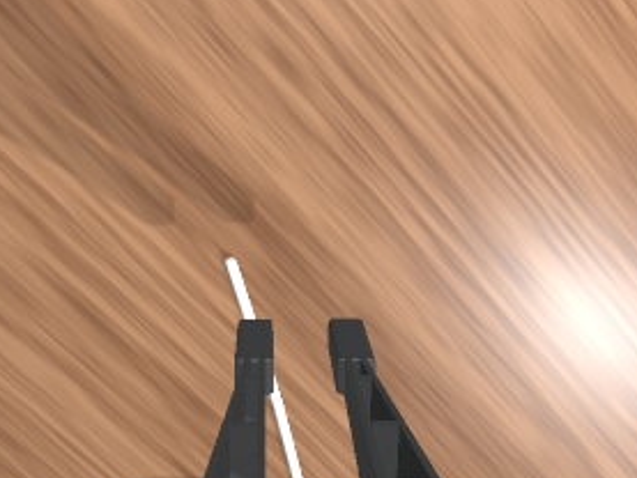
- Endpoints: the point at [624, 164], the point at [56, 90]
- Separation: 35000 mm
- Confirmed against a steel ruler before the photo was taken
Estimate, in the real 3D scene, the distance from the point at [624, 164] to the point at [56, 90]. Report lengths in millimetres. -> 35000 mm can't be right. It looks like about 198 mm.
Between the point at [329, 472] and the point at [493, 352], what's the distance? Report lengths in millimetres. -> 81 mm
